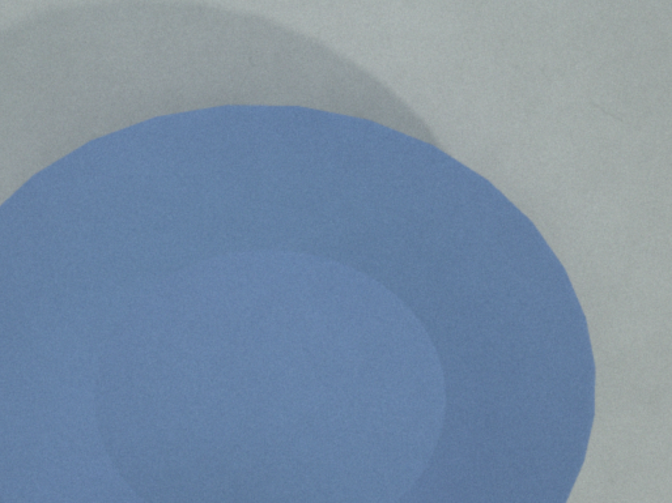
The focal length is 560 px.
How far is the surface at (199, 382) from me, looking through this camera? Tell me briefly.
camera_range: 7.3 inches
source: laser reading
7.3 inches.
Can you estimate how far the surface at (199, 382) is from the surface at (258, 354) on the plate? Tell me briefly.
Straight line: 0.9 inches.
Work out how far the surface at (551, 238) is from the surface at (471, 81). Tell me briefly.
Straight line: 2.2 inches.
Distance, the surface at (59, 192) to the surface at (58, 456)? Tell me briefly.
Straight line: 3.7 inches.
